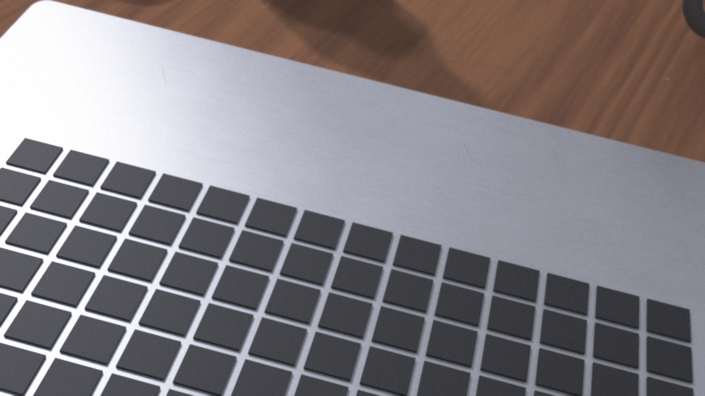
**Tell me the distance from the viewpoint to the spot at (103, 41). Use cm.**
about 44.6 centimetres

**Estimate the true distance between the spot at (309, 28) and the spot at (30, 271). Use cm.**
about 21.2 centimetres

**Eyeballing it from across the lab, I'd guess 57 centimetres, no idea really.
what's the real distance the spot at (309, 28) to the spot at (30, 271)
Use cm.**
about 21.2 centimetres

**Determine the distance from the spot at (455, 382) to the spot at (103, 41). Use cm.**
about 22.8 centimetres

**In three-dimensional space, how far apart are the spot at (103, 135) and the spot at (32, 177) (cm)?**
about 3.7 centimetres

